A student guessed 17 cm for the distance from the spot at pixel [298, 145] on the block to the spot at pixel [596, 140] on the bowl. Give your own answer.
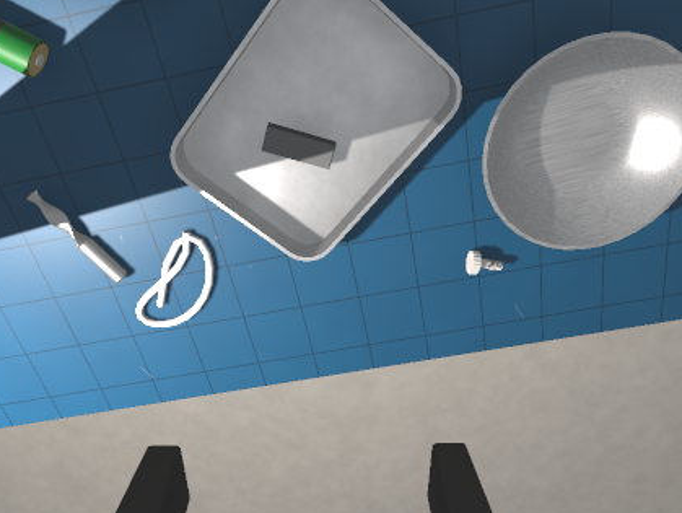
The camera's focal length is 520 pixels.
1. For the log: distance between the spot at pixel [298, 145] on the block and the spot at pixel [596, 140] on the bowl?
~21.9 cm
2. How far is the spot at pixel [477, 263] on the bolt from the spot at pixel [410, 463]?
About 134.3 cm, straight-line.
